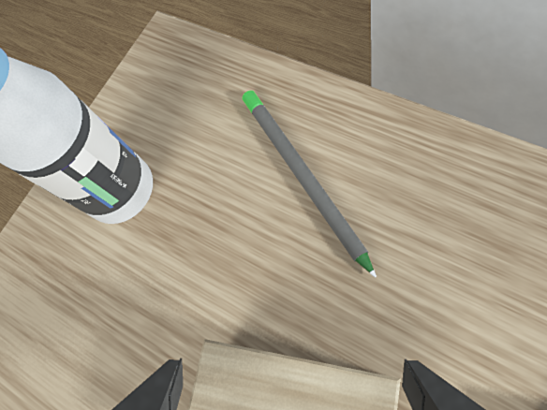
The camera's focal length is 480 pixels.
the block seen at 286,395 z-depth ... 18.9cm
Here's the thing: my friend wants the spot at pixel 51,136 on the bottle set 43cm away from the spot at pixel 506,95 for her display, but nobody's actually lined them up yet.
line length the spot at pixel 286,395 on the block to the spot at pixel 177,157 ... 15.2cm
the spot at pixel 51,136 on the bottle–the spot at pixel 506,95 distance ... 73.2cm
